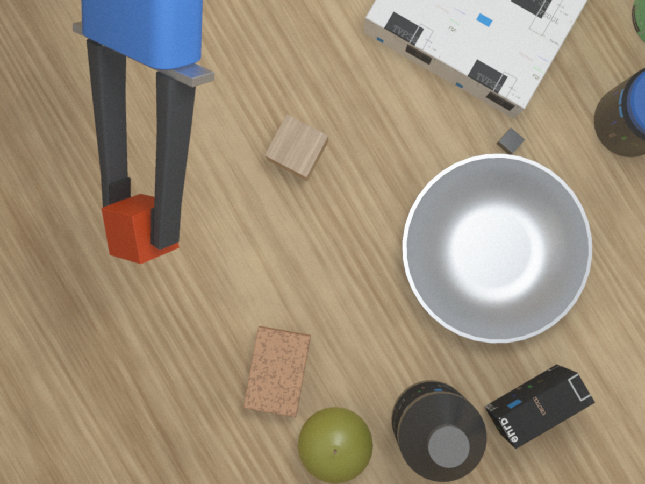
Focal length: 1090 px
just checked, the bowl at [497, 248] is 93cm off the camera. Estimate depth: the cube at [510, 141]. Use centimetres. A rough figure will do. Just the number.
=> 92
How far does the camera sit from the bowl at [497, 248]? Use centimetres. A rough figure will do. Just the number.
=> 93
